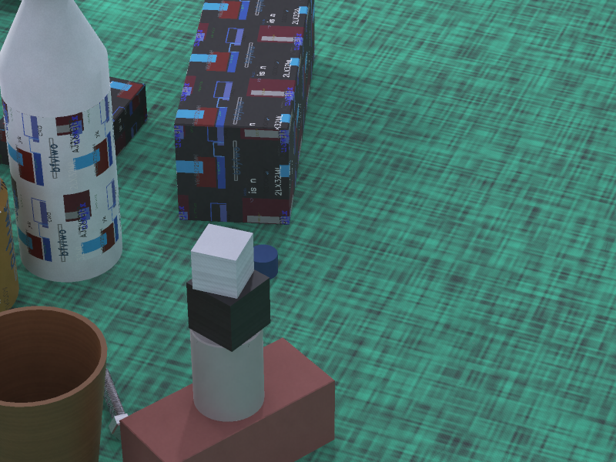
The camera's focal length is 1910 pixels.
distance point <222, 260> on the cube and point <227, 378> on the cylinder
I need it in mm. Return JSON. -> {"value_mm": 73}
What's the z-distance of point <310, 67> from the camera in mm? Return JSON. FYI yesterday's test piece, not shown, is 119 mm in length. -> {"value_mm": 1322}
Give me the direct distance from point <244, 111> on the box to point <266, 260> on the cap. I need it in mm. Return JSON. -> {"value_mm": 95}
